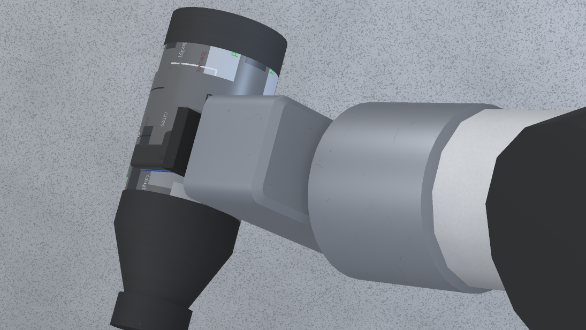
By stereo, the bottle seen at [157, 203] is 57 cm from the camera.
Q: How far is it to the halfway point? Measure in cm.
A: 28.5
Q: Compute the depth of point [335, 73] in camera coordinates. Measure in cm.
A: 109.6
